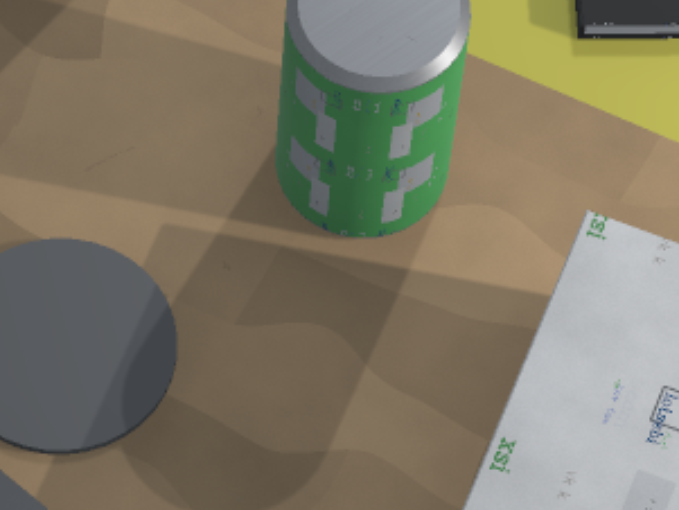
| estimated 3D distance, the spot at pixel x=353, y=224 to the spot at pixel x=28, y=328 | 0.13 metres |
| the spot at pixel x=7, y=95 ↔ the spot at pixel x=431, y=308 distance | 0.18 metres |
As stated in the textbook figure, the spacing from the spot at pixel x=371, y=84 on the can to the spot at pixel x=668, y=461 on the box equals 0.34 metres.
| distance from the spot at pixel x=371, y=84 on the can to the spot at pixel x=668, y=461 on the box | 0.34 metres |
